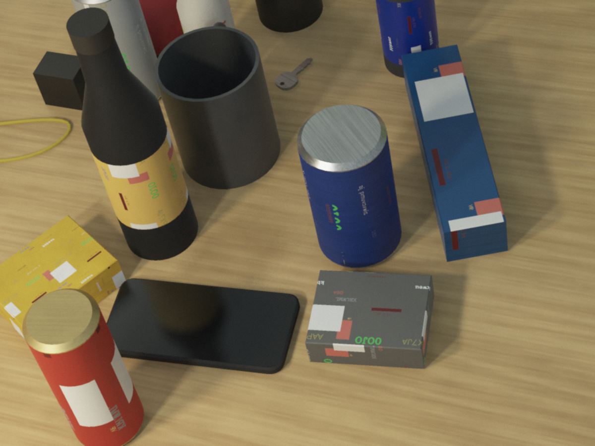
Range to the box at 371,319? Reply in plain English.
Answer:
Somewhere near 40.1 inches.
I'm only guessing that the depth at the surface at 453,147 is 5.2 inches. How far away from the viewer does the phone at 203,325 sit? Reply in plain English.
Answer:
Close to 41.7 inches.
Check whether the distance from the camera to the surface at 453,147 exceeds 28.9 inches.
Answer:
Yes
